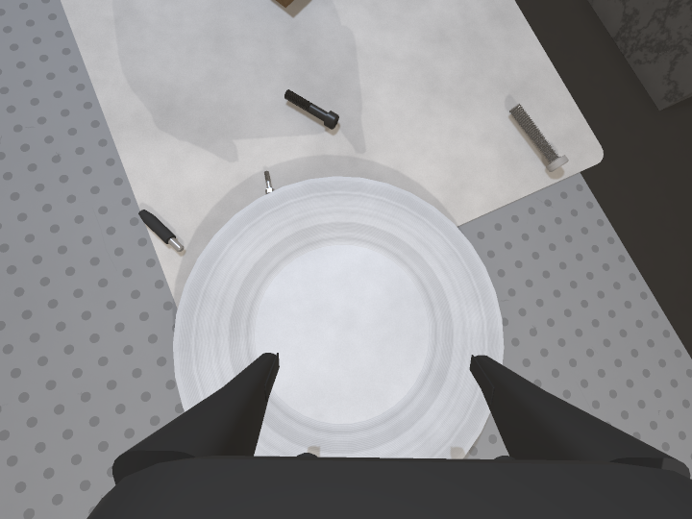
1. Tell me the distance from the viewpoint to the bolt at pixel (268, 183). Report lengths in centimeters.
Depth: 23.7 centimetres.
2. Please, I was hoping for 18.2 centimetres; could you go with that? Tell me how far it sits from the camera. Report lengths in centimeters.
Maybe 23.7 centimetres.
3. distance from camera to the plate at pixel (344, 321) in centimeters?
Looks like 22.6 centimetres.
